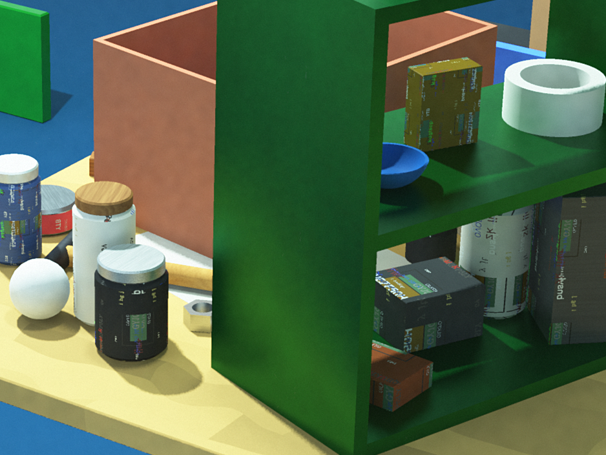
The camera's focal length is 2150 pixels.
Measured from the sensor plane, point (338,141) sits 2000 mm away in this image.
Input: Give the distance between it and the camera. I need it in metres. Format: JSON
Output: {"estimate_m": 2}
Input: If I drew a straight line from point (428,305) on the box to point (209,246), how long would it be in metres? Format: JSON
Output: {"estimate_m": 0.35}
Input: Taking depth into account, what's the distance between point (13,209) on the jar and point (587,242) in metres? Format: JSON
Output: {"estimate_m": 0.66}
